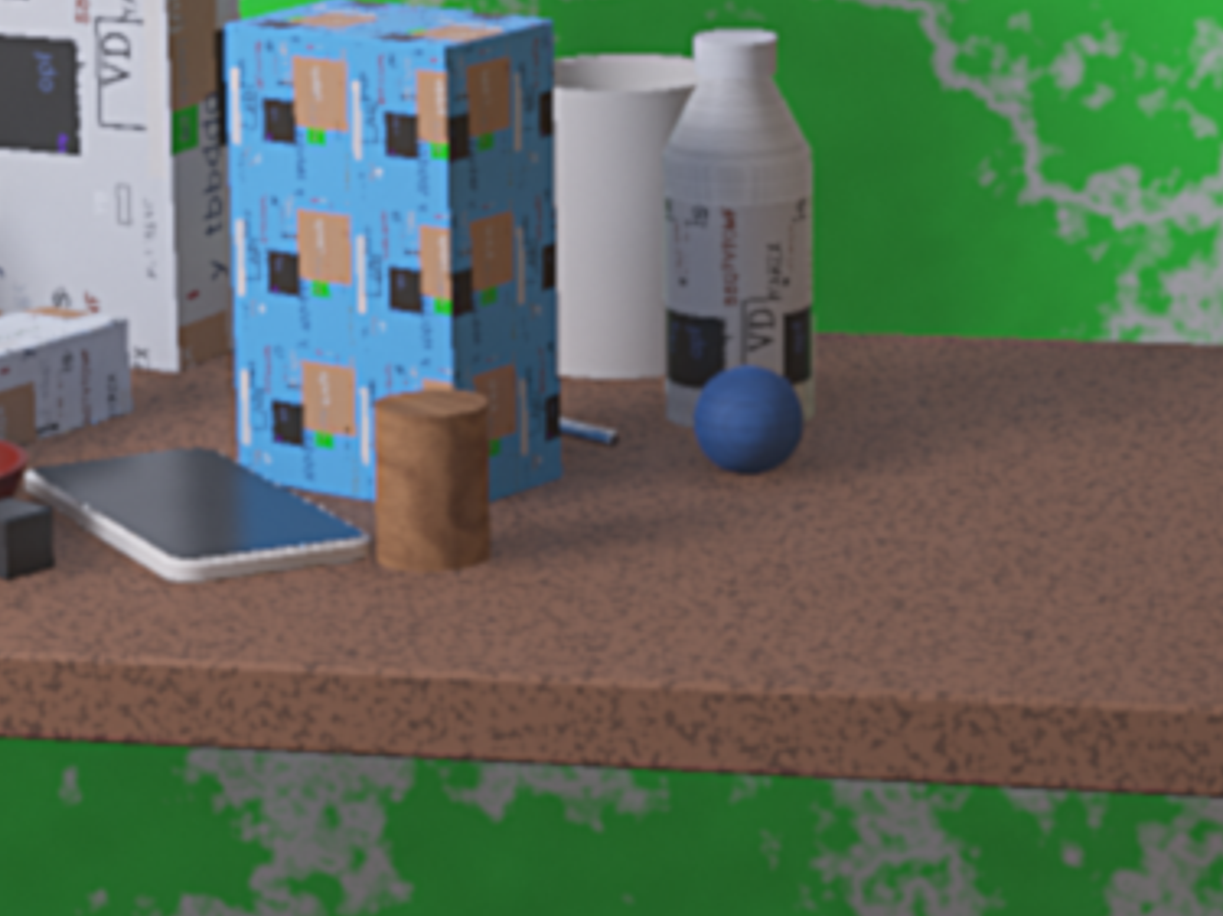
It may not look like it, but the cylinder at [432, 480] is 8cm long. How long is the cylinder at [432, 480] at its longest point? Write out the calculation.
Physical size = 8.0 cm, as given
There's nothing to calculate: the length is 8.0 cm.
